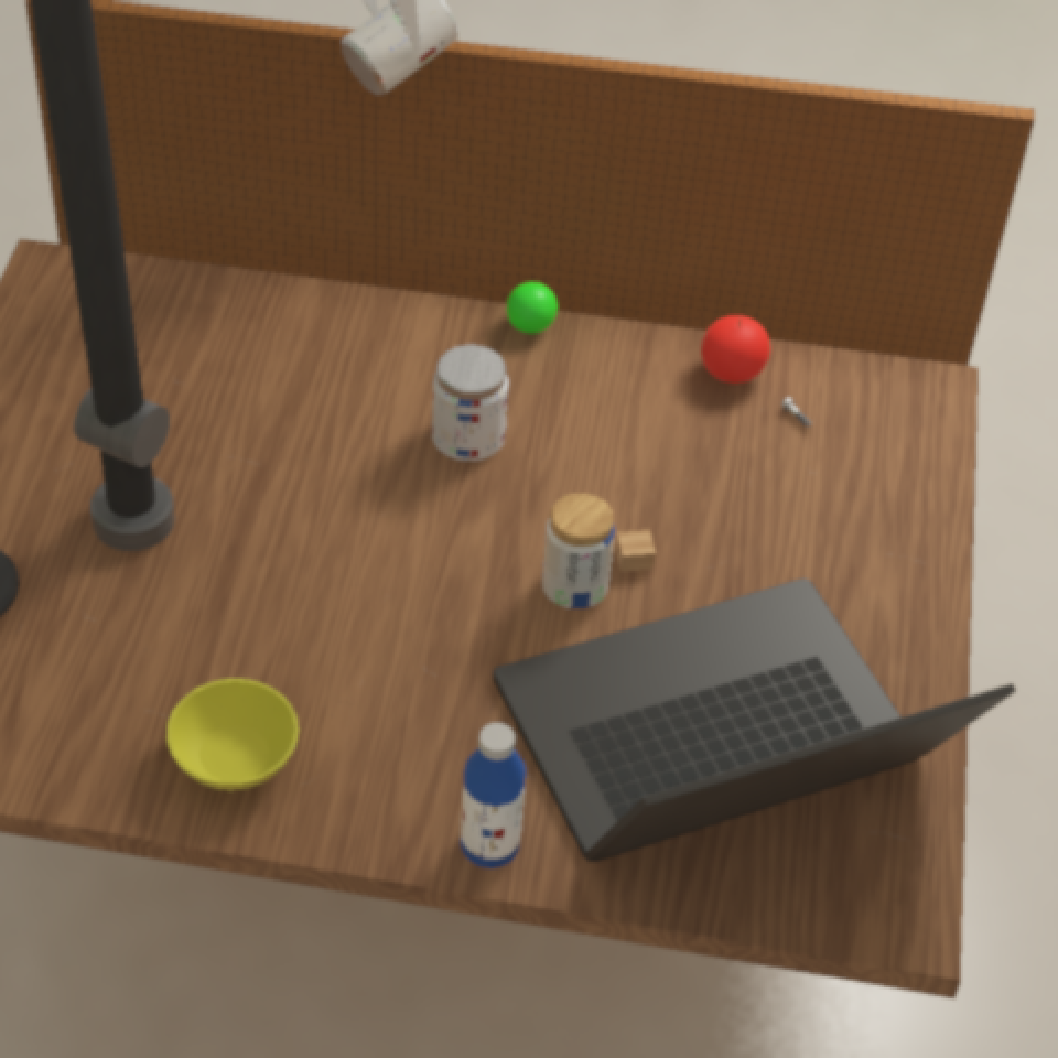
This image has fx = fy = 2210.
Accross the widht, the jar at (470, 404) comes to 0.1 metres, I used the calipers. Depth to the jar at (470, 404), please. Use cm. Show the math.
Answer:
Real size ~ 10.0 cm, as given
Endpoints: (433, 401), (505, 405)
Size in pixels = sqrt((505 - 433)**2 + (405 - 401)**2) = 72 px
Depth = focal length * real size / size in pixels = 2210 * 10.0 / 72 = 306.9 cm
